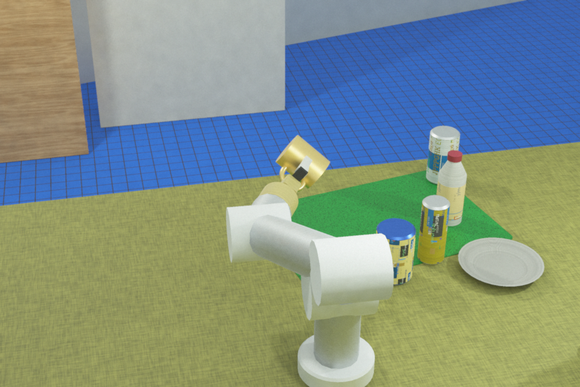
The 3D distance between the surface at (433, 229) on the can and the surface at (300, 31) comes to 9.4 ft.
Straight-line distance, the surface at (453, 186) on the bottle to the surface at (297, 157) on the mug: 1.1 ft.
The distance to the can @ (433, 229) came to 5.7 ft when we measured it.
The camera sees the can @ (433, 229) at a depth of 5.7 ft.
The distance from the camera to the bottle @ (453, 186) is 6.1 ft.
